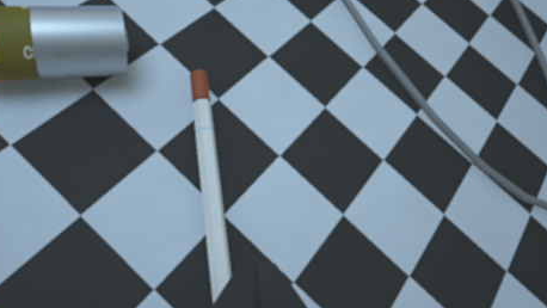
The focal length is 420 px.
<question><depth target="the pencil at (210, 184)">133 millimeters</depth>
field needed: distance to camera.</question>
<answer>The pencil at (210, 184) has a depth from the camera of 133 millimeters.</answer>
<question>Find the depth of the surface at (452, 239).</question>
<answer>The z-distance from the camera to the surface at (452, 239) is 163 millimeters.</answer>
